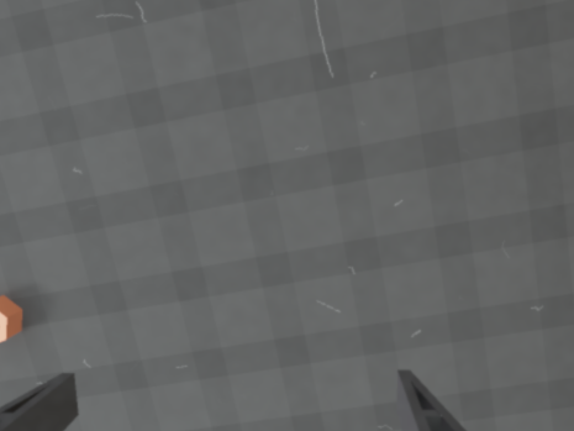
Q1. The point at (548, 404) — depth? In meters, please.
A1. Approx. 0.193 m

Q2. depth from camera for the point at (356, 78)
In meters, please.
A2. Approx. 0.181 m

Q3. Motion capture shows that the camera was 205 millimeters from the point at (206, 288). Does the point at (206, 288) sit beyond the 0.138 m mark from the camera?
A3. Yes

